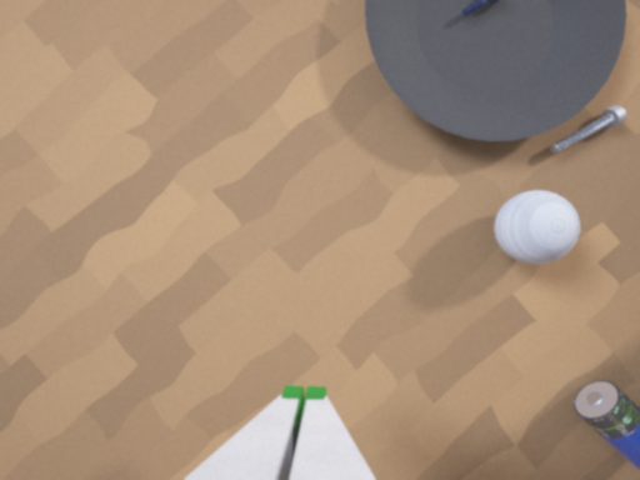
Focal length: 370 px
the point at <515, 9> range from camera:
0.218 m
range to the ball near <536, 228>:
0.182 m
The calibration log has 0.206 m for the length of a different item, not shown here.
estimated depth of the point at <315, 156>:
0.22 m
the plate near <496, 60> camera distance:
0.217 m
